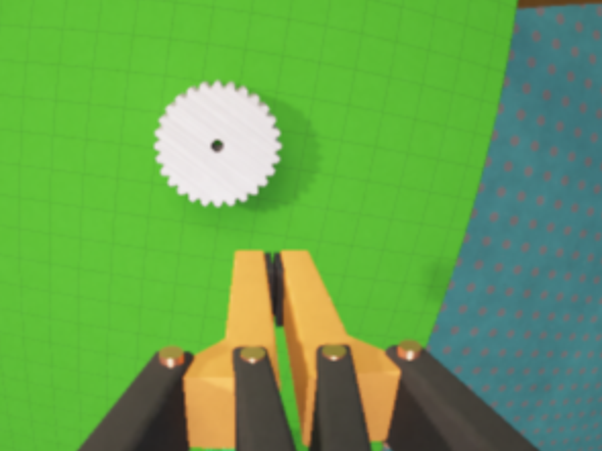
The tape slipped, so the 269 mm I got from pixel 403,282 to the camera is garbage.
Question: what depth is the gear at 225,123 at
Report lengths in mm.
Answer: ~189 mm

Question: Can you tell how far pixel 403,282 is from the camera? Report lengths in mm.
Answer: ~247 mm

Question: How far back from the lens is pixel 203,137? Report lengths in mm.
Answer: ~190 mm

